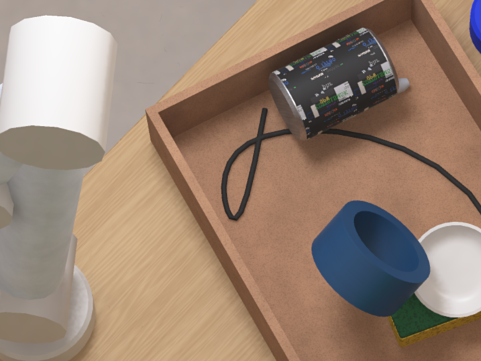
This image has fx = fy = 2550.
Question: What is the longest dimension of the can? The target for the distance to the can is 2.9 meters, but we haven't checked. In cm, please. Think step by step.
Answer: Depth ≈ 248.1 cm
Endpoints: (279, 111), (389, 56)
Span in the image = √((389 - 279)² + (111 - 56)²) = 123 px
Real span = depth × span in the image / focal length = 248.1 × 123 / 2550 = 12.0 cm
